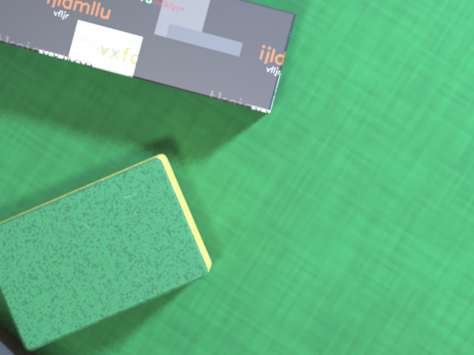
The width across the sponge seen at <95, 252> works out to 5.7cm.
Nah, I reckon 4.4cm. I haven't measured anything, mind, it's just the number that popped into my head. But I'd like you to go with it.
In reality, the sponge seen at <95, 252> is 5.7cm wide.
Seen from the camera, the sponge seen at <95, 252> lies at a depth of 99.9cm.
